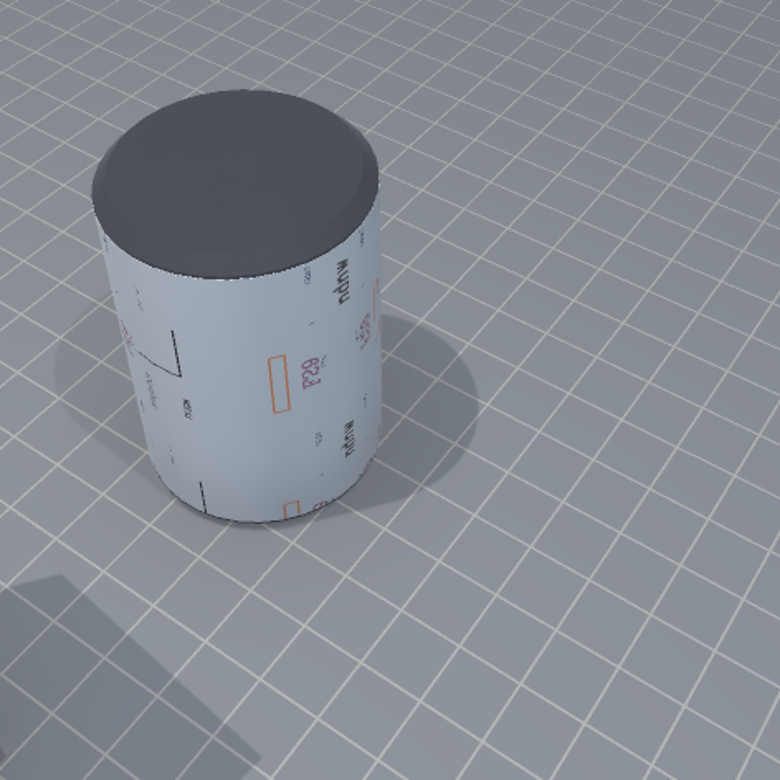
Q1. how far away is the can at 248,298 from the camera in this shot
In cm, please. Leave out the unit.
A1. 29.2

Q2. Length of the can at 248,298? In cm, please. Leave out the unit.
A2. 12.6

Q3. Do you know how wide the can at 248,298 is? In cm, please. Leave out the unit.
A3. 7

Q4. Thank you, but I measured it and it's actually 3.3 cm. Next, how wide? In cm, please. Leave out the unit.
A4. 3.3

